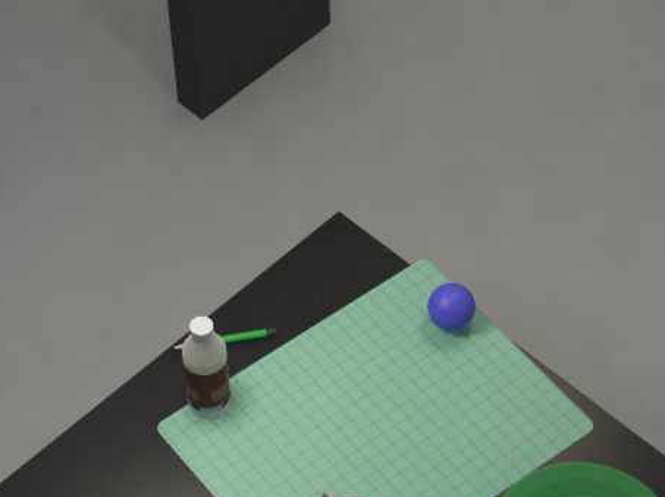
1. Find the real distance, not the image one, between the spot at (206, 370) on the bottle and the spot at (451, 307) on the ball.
Around 0.36 m
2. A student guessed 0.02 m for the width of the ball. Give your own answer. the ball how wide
Around 0.06 m
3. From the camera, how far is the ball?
Around 3.04 m
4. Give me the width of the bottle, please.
Around 0.06 m
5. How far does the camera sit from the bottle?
Around 2.92 m
